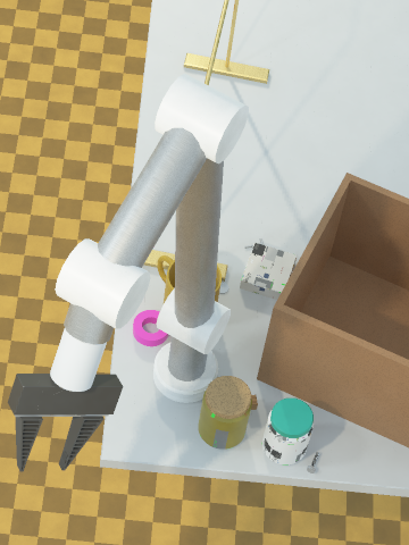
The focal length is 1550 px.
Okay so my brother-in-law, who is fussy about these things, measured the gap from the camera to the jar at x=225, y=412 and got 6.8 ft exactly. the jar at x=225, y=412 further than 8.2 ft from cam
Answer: No
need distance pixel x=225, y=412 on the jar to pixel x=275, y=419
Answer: About 0.2 ft
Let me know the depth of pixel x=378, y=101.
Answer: About 8.3 ft
